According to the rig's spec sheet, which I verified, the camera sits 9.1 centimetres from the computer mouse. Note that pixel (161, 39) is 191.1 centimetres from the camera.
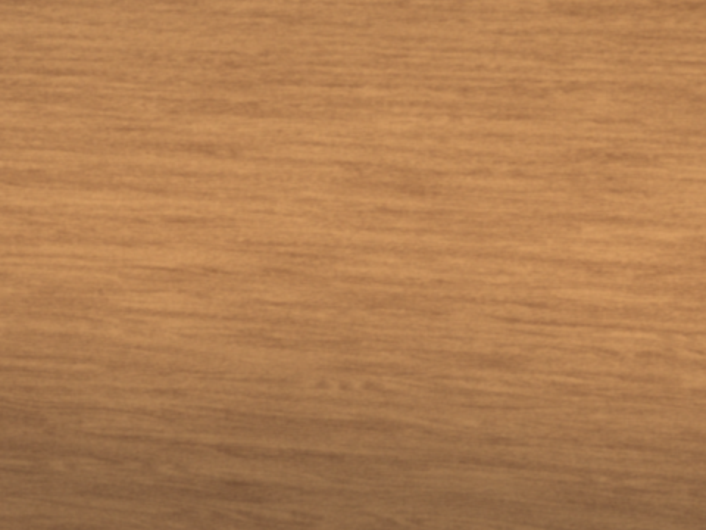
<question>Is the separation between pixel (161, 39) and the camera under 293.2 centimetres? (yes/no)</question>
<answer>Yes</answer>
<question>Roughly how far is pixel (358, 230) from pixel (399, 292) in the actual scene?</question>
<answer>15.6 centimetres</answer>
